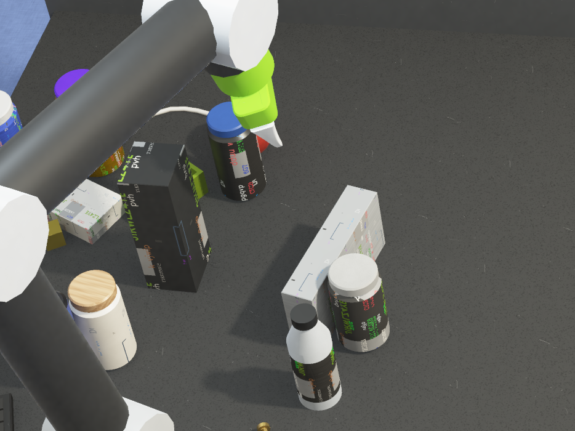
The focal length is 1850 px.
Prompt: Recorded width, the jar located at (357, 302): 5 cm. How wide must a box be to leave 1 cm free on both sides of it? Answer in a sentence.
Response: That would be 7 cm.

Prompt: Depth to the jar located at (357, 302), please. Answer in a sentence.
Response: The depth is 173 cm.

